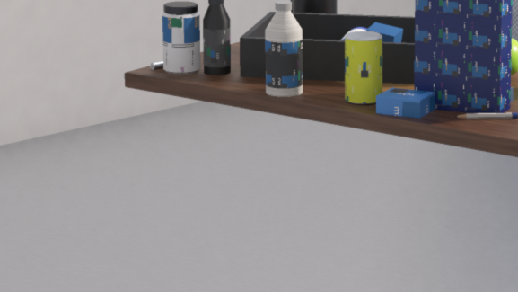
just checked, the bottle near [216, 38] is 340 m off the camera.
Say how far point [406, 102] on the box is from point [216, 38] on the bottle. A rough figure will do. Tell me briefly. Looks like 0.5 m.
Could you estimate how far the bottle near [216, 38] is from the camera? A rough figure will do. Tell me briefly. That 340 m doesn't fit this picture. I'd estimate 3.5 m.
